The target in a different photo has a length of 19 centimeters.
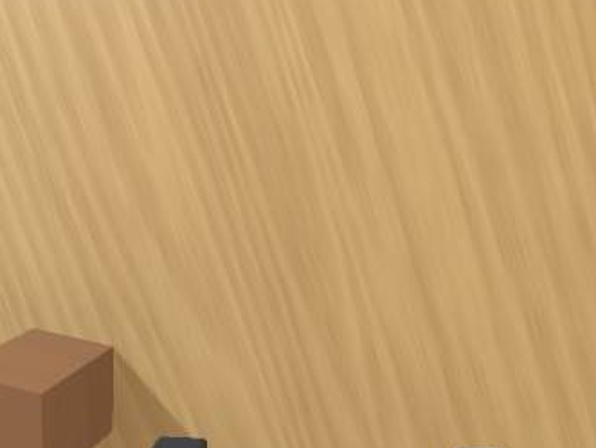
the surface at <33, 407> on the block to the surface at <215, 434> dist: 8 centimeters.
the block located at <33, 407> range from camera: 26 centimeters.
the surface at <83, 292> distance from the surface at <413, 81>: 19 centimeters.
